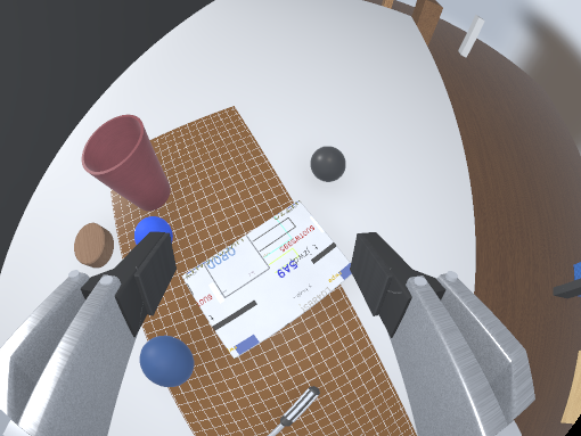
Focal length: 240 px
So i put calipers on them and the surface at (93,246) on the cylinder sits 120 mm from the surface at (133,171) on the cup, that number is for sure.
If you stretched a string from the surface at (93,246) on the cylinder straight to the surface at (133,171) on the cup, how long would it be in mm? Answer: 120 mm
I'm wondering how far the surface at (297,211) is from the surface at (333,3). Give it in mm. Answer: 792 mm
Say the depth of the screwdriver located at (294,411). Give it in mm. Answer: 177 mm
